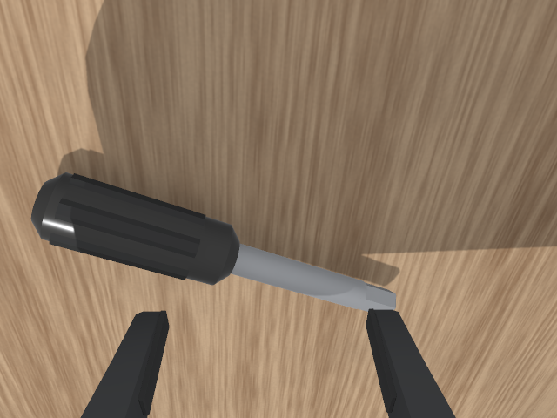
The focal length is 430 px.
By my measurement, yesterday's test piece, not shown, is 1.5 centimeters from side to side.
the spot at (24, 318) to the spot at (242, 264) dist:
7.2 centimeters
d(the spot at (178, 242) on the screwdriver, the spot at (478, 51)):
7.4 centimeters
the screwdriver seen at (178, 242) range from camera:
9.3 centimeters
